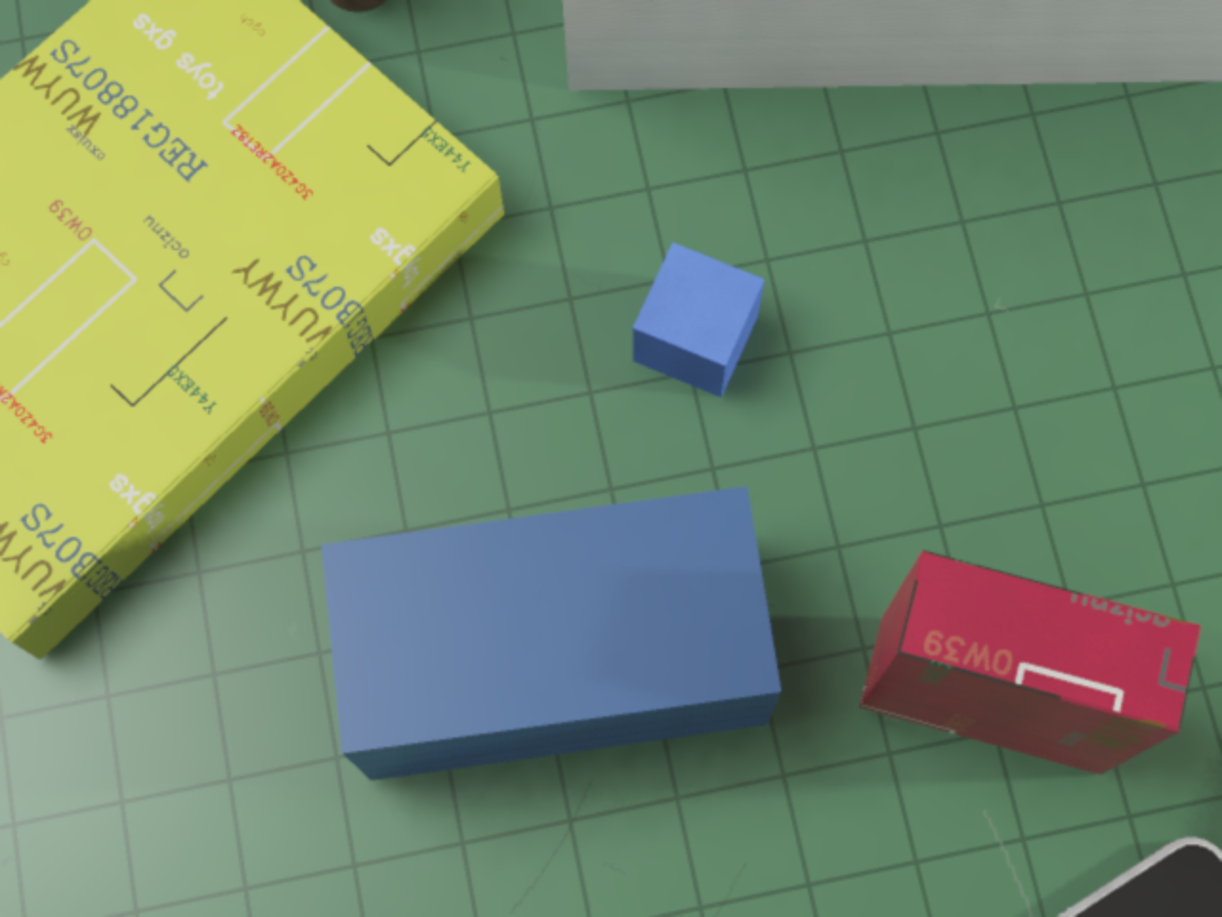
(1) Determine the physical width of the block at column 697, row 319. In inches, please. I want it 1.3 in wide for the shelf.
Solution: 1.2 in
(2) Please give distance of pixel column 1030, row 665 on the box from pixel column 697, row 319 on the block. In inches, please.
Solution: 5.9 in
